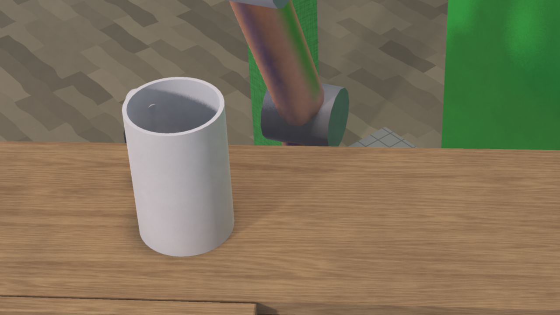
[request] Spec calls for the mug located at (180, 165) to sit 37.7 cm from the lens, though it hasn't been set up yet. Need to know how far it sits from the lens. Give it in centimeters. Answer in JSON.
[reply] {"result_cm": 83.7}
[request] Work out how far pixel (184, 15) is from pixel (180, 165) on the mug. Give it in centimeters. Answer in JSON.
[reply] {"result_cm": 235.3}
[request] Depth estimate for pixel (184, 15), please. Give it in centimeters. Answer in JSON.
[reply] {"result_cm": 315.6}
